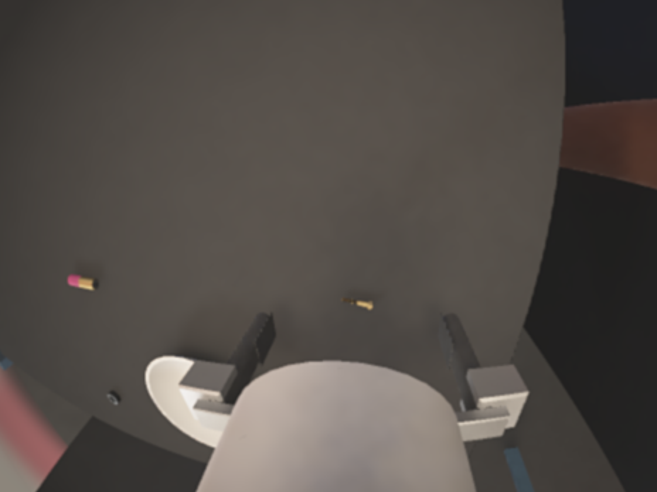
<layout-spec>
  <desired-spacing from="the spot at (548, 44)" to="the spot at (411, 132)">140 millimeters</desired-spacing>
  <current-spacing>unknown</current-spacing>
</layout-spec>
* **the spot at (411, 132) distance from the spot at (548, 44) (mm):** 109
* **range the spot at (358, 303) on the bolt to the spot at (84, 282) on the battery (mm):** 251
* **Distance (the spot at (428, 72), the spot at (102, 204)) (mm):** 255
